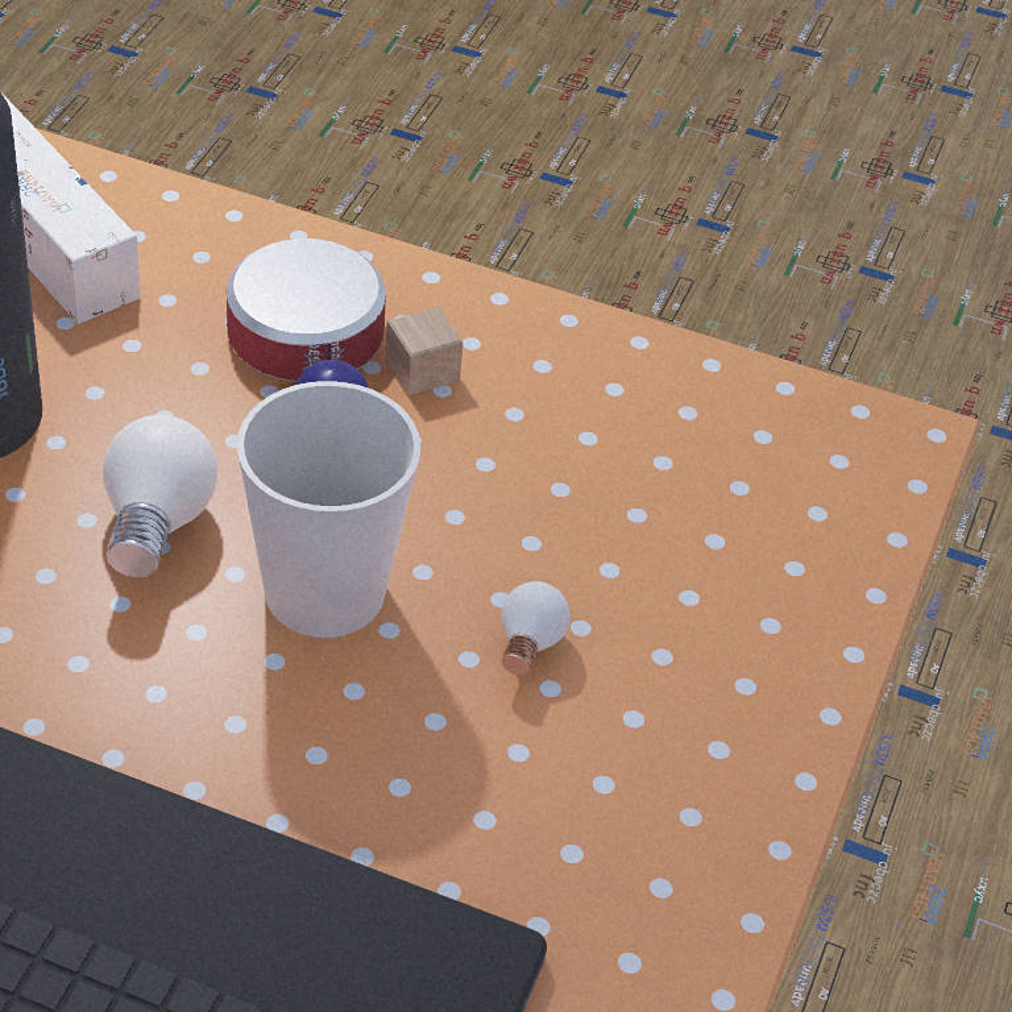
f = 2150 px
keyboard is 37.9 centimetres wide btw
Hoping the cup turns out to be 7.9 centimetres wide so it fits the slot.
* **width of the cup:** 7.3 centimetres.
